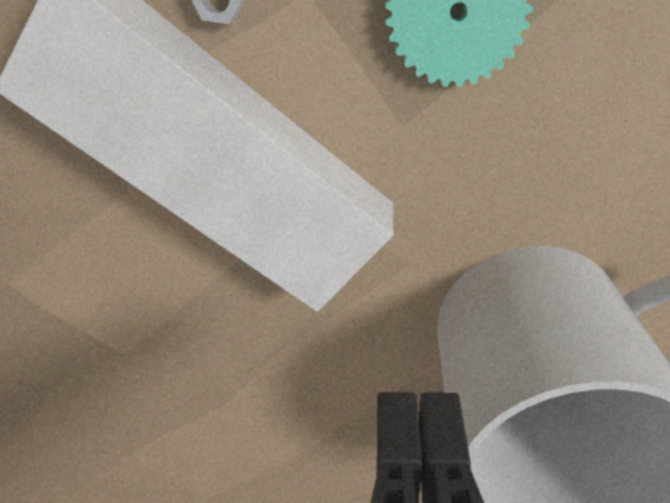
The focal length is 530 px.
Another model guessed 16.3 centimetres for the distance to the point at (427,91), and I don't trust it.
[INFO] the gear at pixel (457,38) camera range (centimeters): 18.4
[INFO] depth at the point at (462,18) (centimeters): 18.4
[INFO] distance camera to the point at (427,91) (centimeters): 20.3
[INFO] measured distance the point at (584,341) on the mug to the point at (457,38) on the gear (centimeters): 11.3
